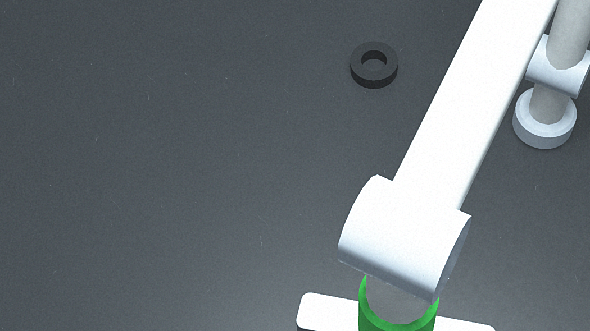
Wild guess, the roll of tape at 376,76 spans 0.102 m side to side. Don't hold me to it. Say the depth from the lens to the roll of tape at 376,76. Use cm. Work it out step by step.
Actual size: about 5.8 cm
Edges: (350, 65), (397, 65)
Apparent size = 397 - 350 = 47 px
Focal length: about 920 px
Depth = focal length * actual size / apparent size = 920 * 5.8 / 47 = 113.5 cm
